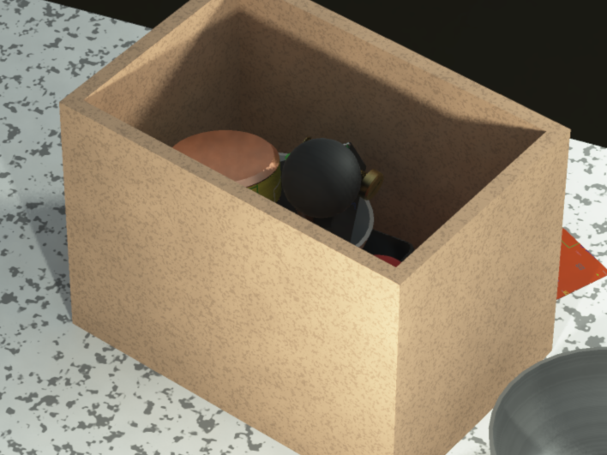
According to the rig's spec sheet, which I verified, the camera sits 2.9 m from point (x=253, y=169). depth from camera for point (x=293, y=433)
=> 2.9 m
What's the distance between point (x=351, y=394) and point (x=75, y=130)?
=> 0.3 m
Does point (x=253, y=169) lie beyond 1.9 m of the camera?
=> Yes
